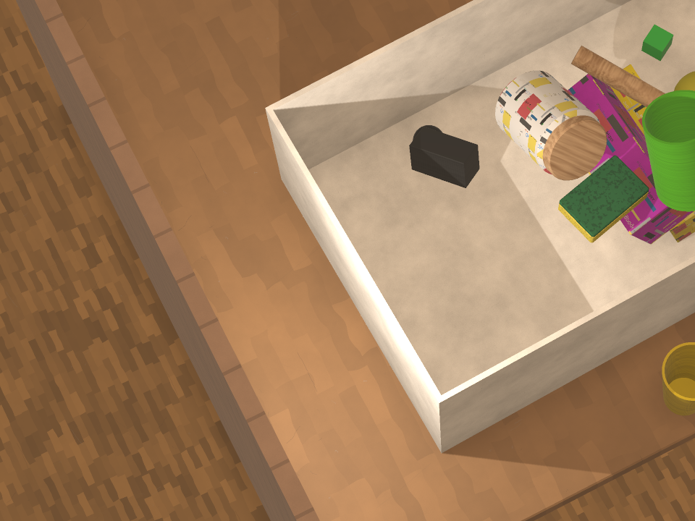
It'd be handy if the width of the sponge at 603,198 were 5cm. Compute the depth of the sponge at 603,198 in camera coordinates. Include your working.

Actual size ~ 6.2 cm
Edges: (586, 178), (620, 219)
Size in pixels = sqrt((620 - 586)**2 + (219 - 178)**2) = 53 px
Focal length ~ 2110 px
Distance from the camera = focal length * actual size / size in pixels = 2110 * 6.2 / 53 = 246.8 cm
